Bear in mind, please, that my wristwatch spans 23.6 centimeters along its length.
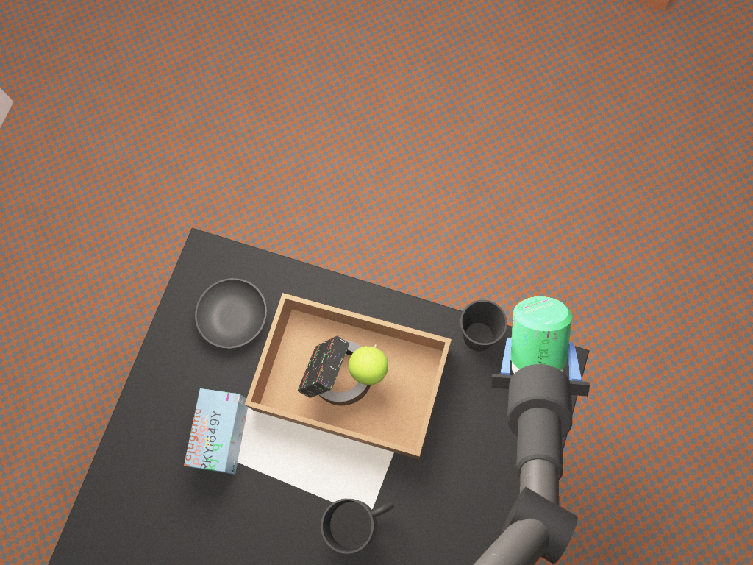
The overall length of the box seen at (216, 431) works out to 12.7 centimeters.
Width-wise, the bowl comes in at 12.8 centimeters.
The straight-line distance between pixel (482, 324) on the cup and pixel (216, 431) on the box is 49.3 centimeters.
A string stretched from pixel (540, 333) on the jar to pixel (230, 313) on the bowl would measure 63.6 centimeters.
